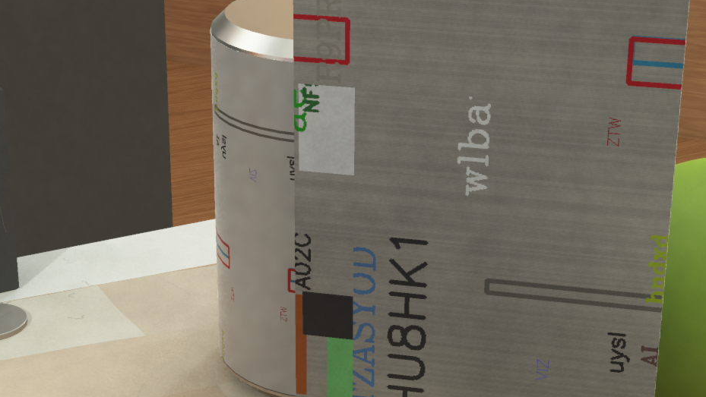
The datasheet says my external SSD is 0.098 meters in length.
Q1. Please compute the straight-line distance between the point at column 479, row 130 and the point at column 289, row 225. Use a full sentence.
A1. The straight-line distance between the point at column 479, row 130 and the point at column 289, row 225 is 0.088 meters.

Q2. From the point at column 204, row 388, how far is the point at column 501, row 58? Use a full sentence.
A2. A string stretched from the point at column 204, row 388 to the point at column 501, row 58 would measure 0.162 meters.

